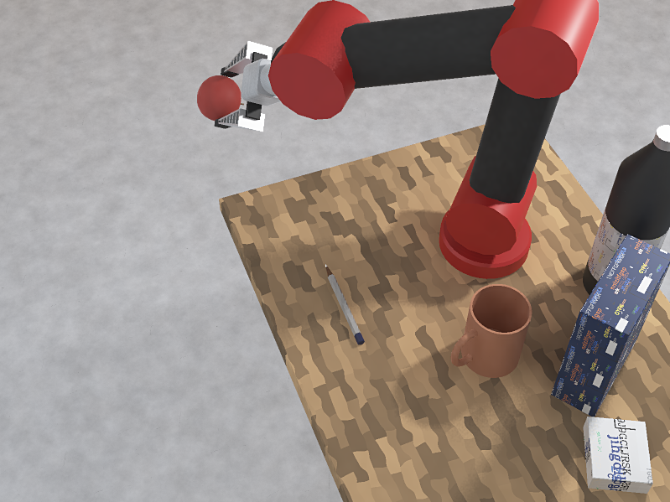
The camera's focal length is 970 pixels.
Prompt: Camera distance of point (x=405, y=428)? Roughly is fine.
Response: 1.3 m

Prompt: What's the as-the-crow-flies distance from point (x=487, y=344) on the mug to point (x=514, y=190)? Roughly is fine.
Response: 0.2 m

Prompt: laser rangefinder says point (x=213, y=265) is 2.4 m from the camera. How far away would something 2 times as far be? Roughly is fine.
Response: 4.8 m

